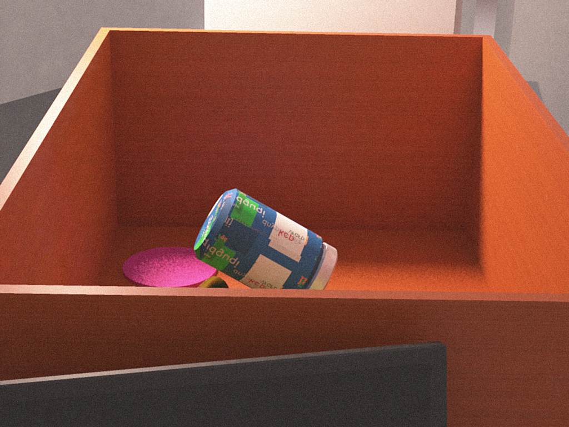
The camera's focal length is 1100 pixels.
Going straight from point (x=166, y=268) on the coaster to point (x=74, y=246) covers 17.5 cm.
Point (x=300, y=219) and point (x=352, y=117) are 12.8 cm apart.
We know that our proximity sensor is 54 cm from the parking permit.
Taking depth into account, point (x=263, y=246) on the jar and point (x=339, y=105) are 23.9 cm apart.
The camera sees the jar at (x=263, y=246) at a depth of 97.2 cm.
